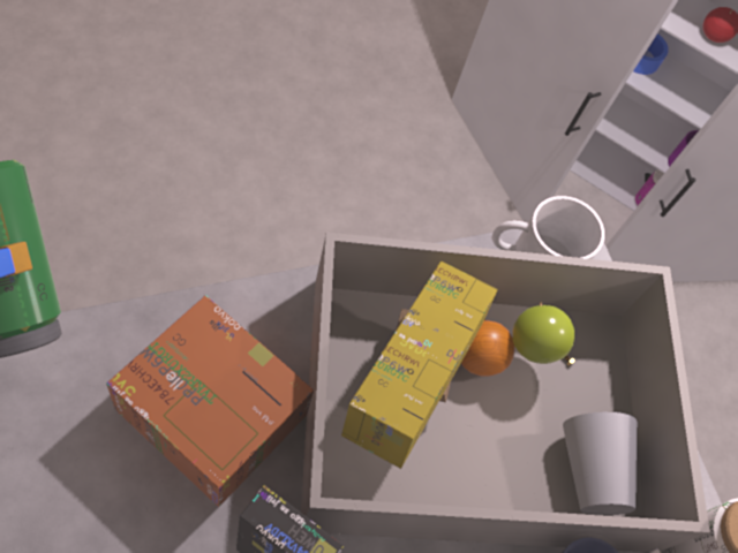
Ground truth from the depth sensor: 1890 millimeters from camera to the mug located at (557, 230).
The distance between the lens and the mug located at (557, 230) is 1890 millimeters.
